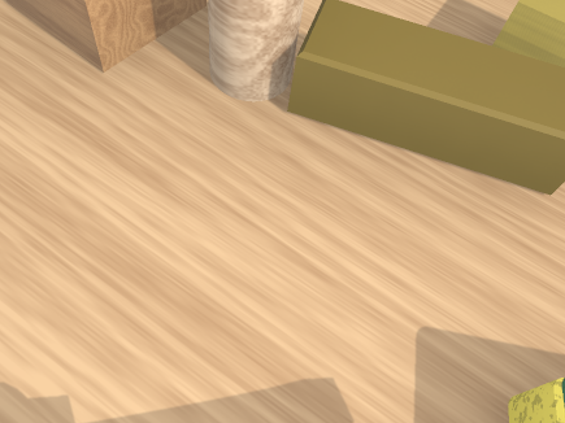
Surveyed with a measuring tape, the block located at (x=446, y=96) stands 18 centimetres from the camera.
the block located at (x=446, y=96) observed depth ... 18 centimetres
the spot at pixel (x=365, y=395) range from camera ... 15.5 centimetres
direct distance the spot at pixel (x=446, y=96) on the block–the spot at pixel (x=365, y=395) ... 10.8 centimetres
